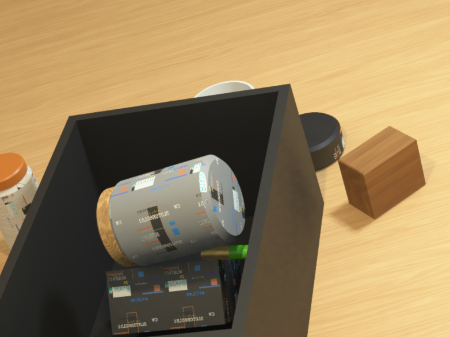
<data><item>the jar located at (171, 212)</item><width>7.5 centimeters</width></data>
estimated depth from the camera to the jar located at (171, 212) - 93.5 centimeters
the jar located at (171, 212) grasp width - 7.5 centimeters
